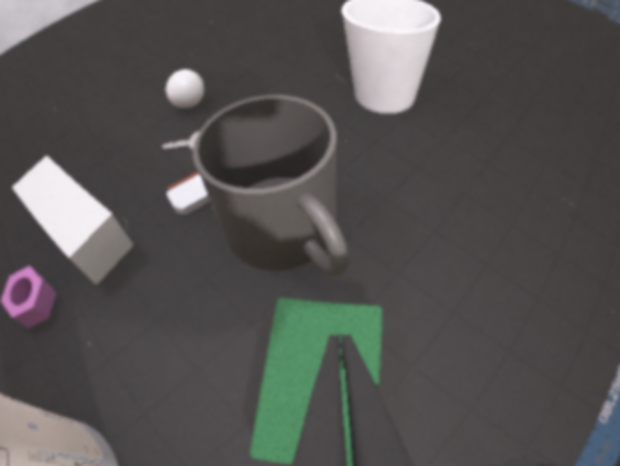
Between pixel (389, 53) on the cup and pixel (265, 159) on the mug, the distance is 13.6 cm.
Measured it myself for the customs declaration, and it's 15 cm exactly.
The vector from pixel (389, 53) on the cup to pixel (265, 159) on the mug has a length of 15 cm.
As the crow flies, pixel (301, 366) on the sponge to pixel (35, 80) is 65.2 cm.
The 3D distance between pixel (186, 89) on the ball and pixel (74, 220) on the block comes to 19.3 cm.
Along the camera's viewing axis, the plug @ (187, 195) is 31.6 cm out.
